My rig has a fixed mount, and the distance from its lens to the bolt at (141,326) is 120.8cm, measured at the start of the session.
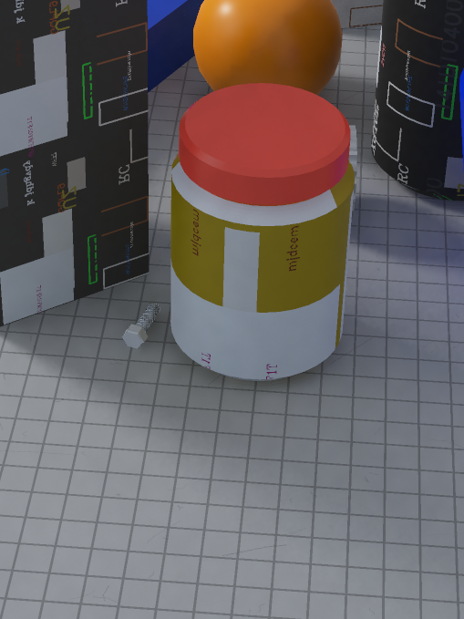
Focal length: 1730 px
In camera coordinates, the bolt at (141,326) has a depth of 120.8cm.
